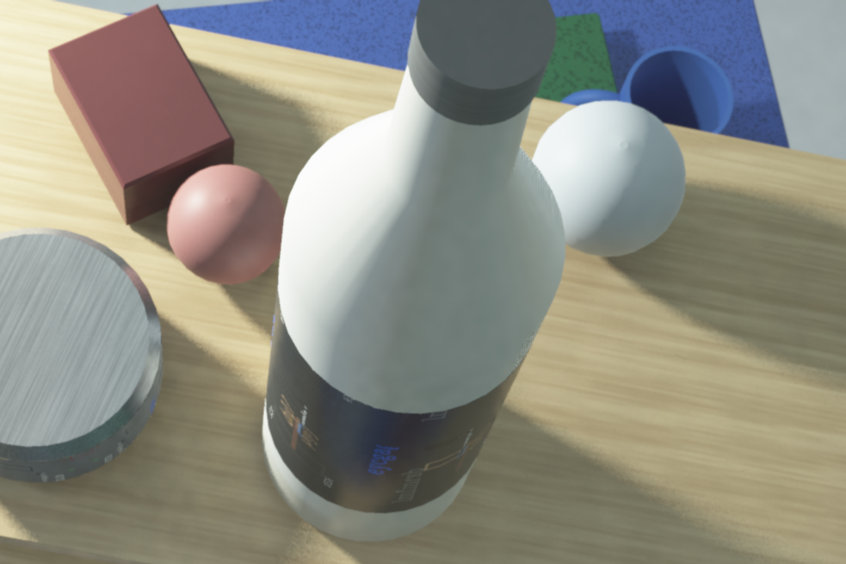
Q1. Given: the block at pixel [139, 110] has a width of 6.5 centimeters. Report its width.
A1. 6.5 centimeters

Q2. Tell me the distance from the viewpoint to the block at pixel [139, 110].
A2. roughly 90.6 centimeters

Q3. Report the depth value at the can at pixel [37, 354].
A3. roughly 86 centimeters

